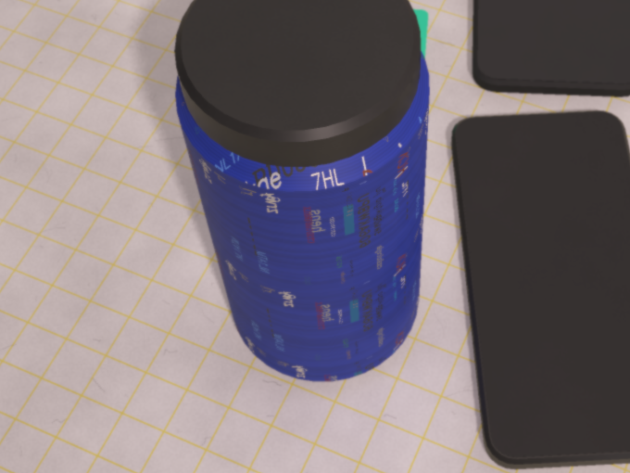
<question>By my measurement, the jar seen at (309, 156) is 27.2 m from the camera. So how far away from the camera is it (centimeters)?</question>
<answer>About 27.2 cm, going by the photo. Is 27.2 m a typo?</answer>
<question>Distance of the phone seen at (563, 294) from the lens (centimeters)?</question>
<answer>39.7 cm</answer>
